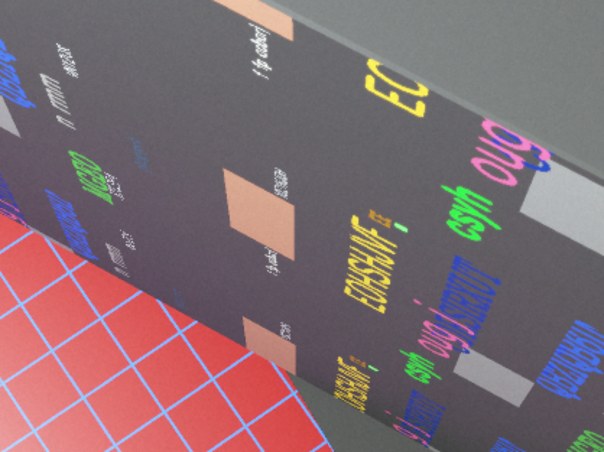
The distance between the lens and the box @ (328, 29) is 28.8 cm.
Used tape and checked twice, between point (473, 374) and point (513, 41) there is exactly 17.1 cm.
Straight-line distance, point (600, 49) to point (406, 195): 6.5 cm.
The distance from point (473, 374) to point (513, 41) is 17.1 cm.
